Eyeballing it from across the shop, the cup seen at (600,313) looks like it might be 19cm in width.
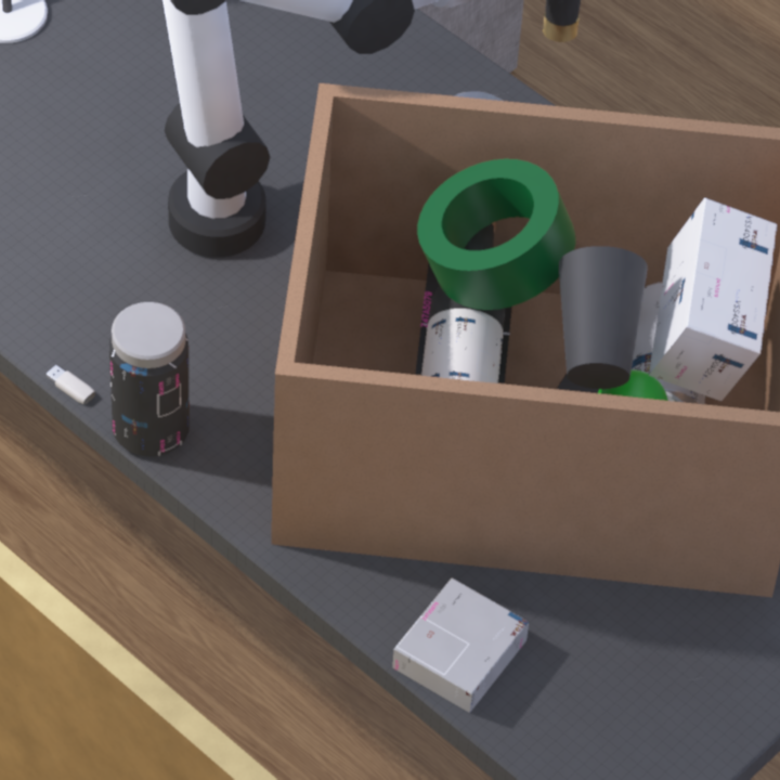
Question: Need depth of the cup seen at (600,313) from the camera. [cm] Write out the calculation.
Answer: Physical size ~ 5.9 cm
Edges: (562, 317), (639, 317)
Size in the image = 639 - 562 = 77 px
Focal length ~ 3330 px
Distance from the camera = focal length * physical size / size in the image = 3330 * 5.9 / 77 = 255.2 cm
